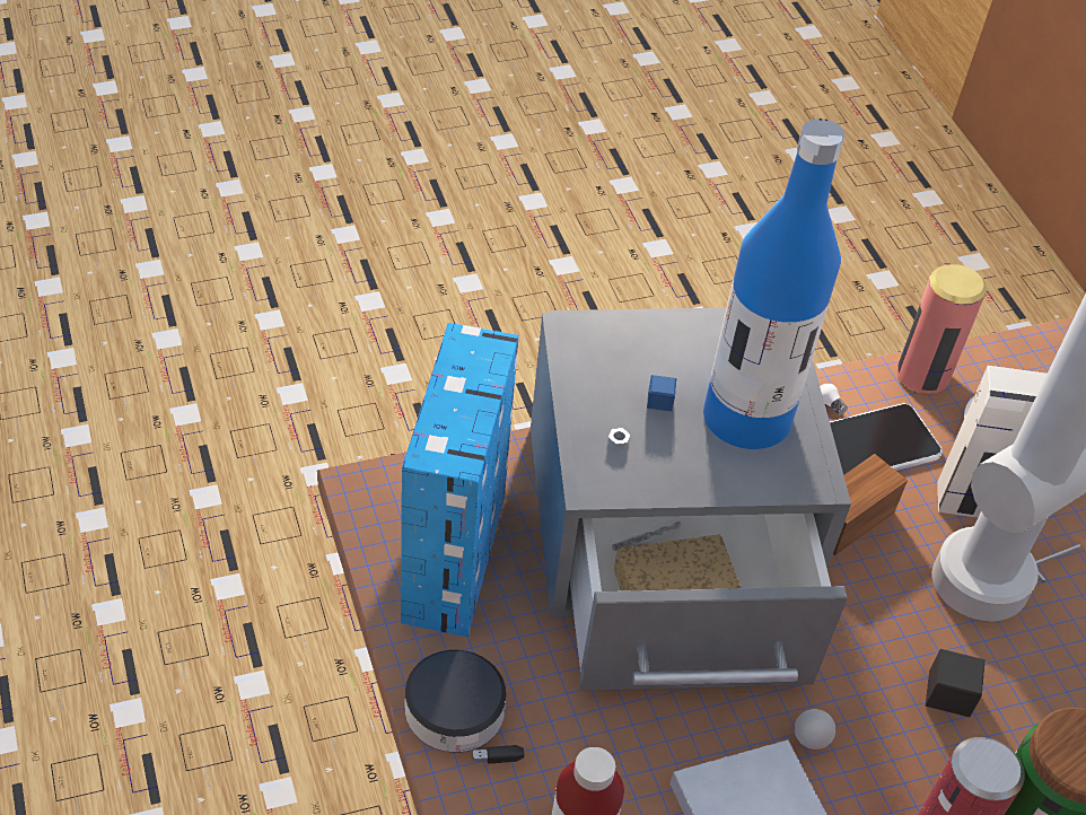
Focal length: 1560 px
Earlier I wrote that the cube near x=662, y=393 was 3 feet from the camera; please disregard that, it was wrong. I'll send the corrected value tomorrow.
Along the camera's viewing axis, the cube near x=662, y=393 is 4 feet out.
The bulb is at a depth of 5 feet.
